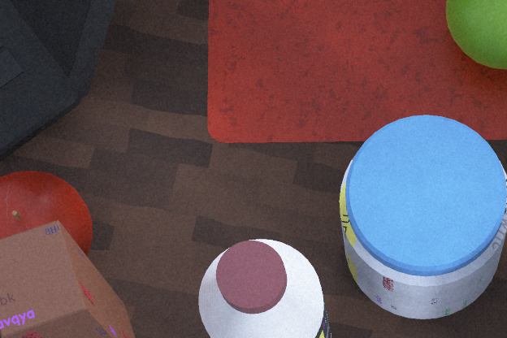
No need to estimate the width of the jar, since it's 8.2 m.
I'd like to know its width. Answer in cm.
That 8.2 m doesn't fit this picture. I'd estimate 8.2 cm.
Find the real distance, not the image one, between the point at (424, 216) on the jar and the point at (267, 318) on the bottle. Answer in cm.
~10.1 cm
